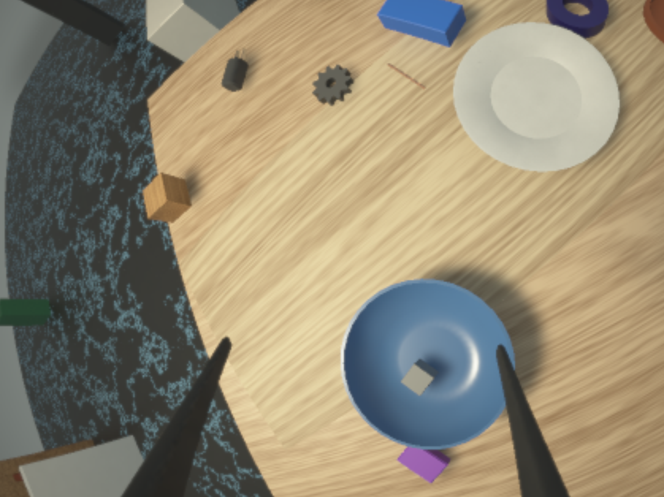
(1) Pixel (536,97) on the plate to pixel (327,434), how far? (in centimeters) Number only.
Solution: 39
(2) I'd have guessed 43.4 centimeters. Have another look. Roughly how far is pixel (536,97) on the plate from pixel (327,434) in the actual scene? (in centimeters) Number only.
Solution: 39
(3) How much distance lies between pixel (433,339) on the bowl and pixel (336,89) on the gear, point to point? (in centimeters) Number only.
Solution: 26.8
